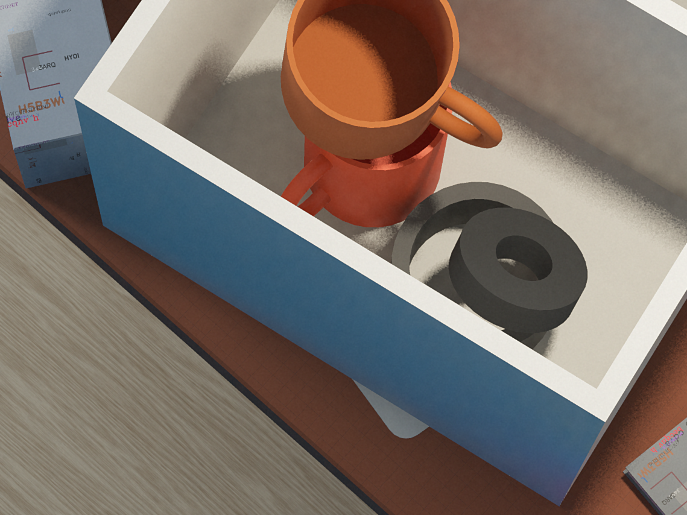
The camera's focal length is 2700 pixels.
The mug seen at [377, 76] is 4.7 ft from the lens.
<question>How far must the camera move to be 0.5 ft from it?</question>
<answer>4.2 ft</answer>
